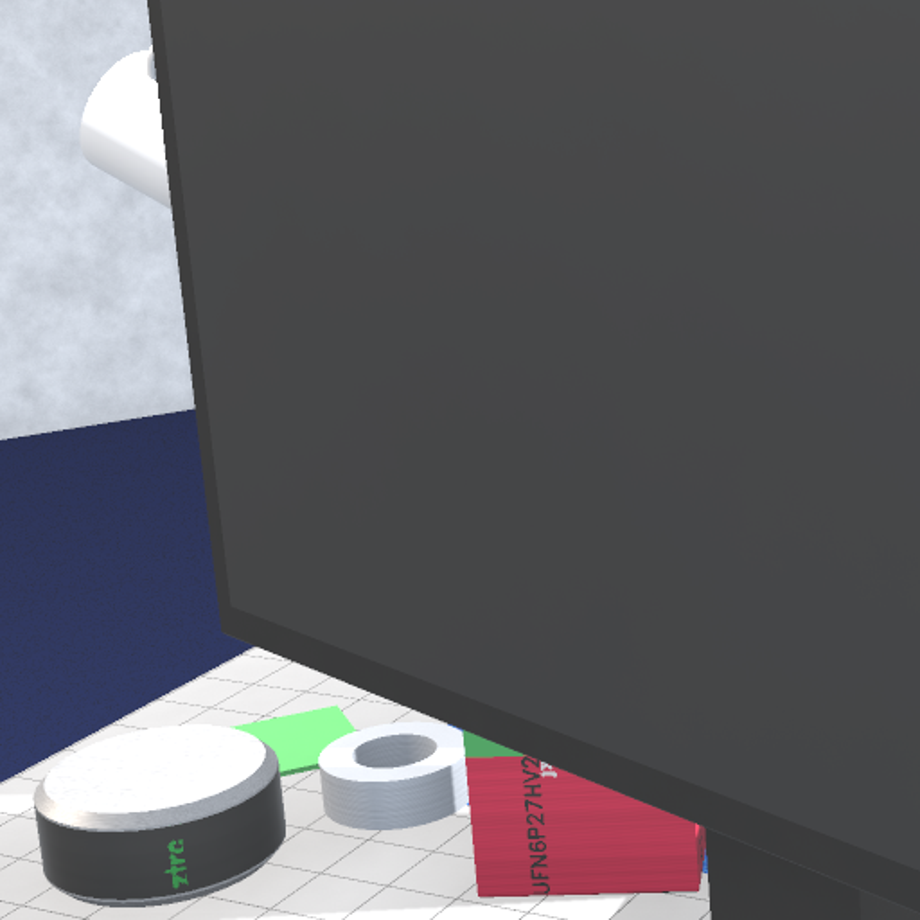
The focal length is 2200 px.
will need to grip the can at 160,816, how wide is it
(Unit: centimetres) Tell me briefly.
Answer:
About 8.3 centimetres across.
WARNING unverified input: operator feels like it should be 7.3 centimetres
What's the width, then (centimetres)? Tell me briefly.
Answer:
The can at 160,816: about 8.3 centimetres.
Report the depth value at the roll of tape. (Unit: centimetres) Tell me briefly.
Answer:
80.1 centimetres, roughly.
